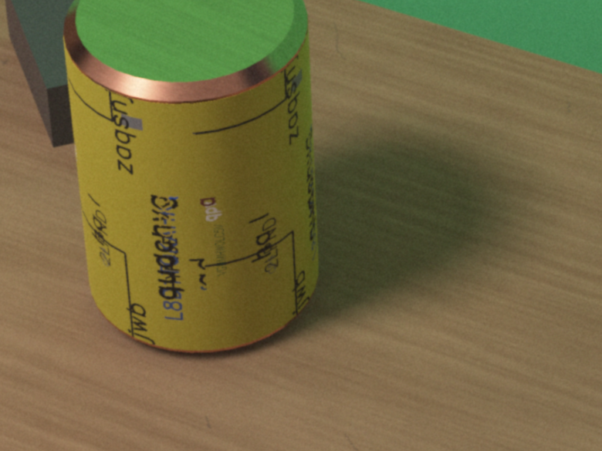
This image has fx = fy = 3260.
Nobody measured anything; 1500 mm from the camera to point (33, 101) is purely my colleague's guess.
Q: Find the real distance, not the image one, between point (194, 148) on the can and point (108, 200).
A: 41 mm
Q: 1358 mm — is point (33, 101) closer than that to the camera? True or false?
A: true
